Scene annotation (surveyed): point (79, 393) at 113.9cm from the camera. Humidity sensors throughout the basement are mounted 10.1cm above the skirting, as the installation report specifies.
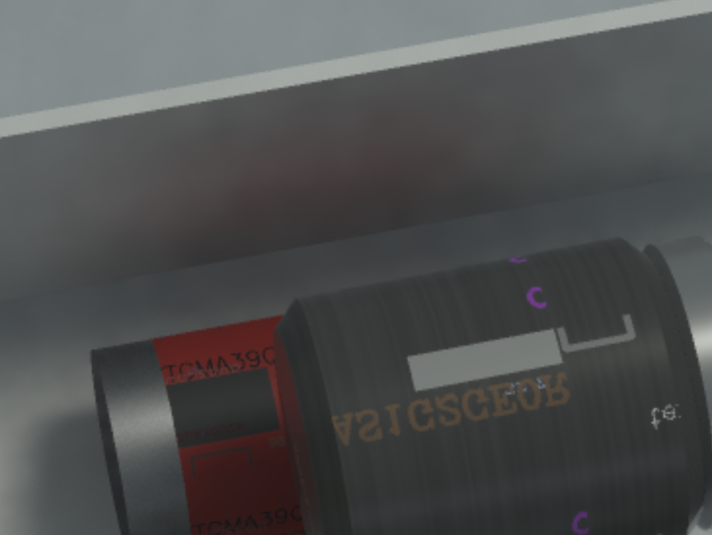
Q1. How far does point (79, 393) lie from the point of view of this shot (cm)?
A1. 113.9cm

